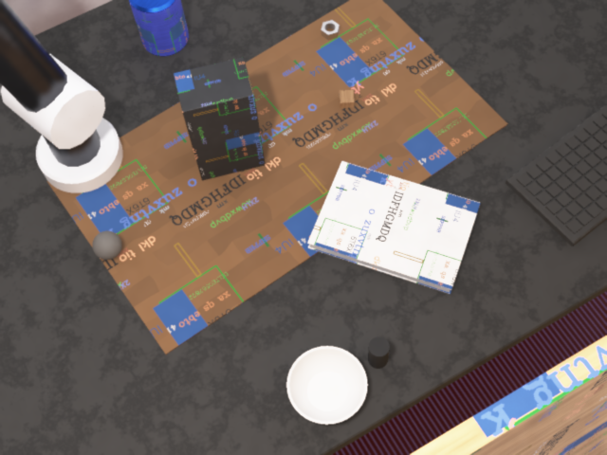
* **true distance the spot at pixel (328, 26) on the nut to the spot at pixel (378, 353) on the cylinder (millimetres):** 556
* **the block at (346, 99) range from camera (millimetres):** 1334
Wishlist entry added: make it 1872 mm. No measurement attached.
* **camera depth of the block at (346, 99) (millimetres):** 1334
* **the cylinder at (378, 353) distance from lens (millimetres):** 1120
